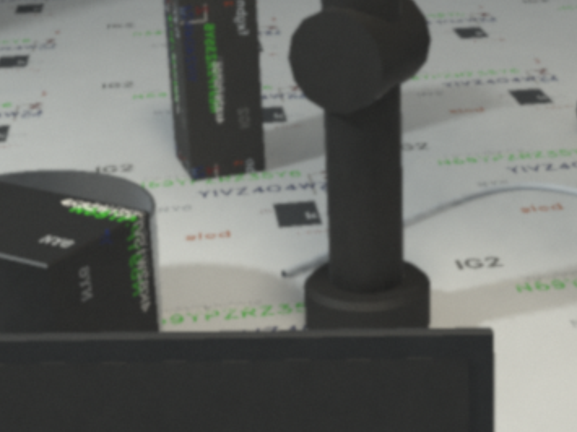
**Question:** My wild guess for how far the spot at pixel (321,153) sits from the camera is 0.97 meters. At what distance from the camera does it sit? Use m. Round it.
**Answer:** 1.24 meters

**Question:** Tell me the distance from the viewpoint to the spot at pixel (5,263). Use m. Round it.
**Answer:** 0.51 meters

